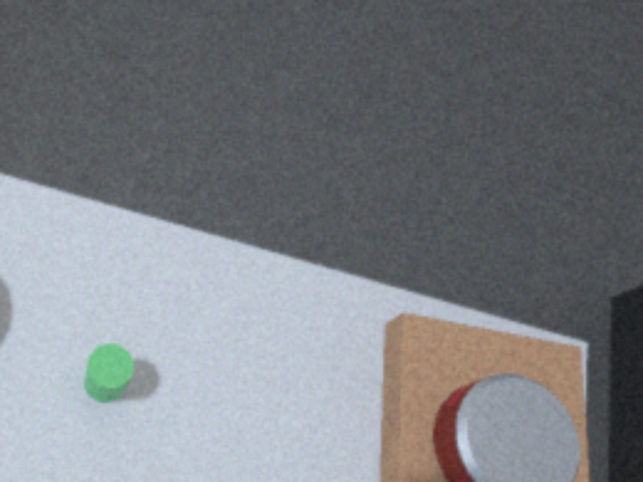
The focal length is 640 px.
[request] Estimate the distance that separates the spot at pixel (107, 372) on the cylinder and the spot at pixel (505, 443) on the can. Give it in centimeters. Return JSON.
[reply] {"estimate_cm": 24.7}
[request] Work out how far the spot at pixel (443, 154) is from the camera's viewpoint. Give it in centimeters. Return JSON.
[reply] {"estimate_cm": 190.3}
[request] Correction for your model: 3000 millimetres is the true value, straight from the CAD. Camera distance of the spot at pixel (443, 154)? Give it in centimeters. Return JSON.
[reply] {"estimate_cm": 300}
